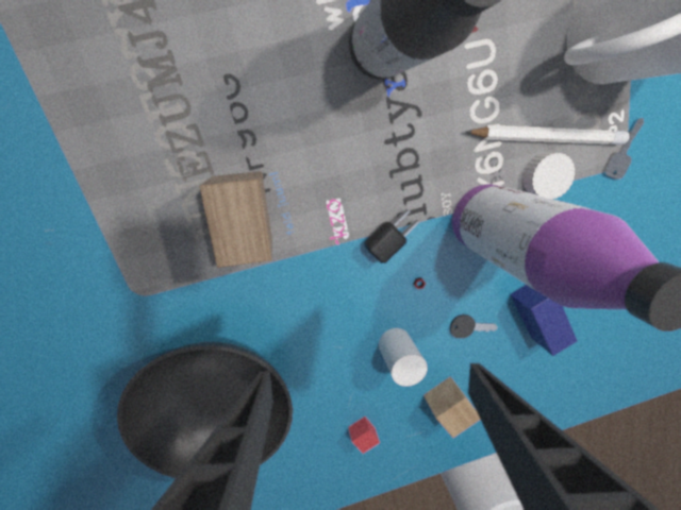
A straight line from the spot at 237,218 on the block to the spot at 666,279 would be 0.23 m long.
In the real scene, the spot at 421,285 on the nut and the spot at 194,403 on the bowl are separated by 0.23 m, point to point.
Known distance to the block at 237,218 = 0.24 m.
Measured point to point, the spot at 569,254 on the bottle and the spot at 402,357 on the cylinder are 0.15 m apart.
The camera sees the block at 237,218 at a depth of 0.24 m.
